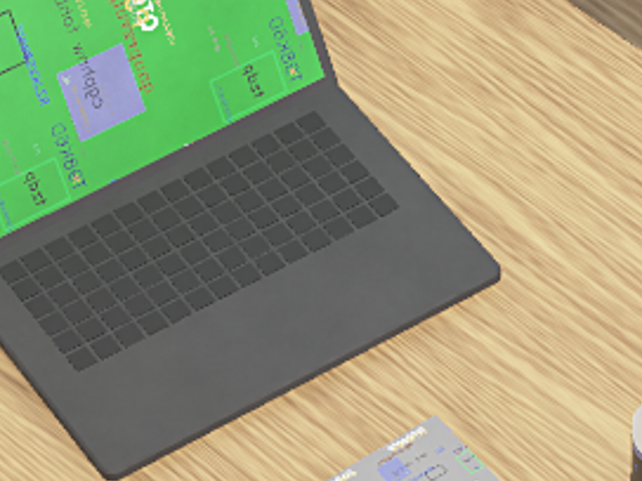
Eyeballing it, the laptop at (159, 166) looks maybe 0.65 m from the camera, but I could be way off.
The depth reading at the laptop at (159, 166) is 3.13 m.
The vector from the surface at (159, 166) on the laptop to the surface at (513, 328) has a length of 0.29 m.
